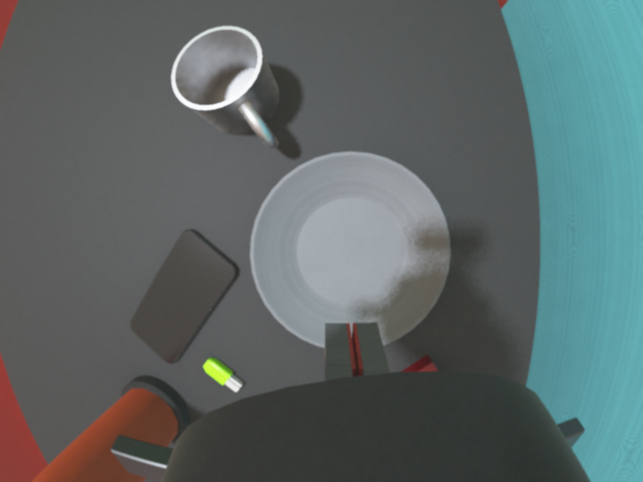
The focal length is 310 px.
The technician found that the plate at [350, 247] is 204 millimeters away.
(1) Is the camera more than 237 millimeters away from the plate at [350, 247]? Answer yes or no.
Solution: No
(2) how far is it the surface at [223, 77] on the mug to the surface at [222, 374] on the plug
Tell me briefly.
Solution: 222 millimeters
